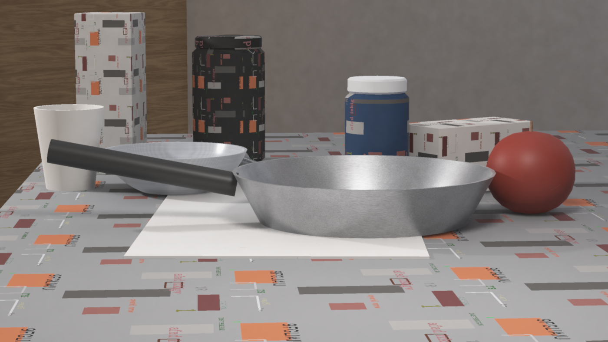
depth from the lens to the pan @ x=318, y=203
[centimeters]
118 cm.
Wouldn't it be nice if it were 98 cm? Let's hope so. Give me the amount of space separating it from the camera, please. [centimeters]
118 cm.
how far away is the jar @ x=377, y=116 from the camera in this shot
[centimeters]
140.6 cm.
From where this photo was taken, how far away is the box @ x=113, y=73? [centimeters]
158.7 cm.
